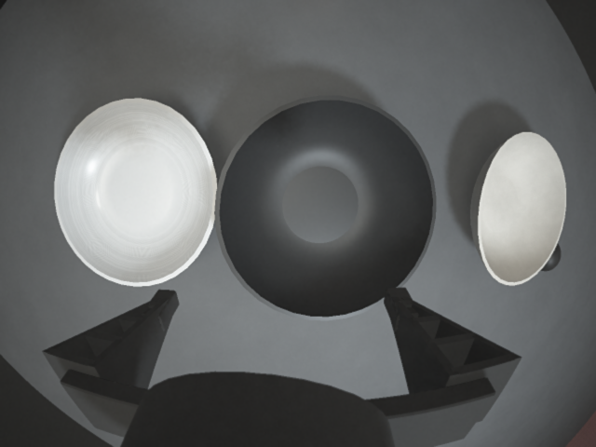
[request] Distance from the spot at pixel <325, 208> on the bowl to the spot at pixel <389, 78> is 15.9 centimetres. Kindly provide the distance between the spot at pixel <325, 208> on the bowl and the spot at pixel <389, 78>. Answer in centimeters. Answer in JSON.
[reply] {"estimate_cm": 15.9}
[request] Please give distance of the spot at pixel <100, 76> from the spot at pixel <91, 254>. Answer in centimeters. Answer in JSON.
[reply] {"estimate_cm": 19.1}
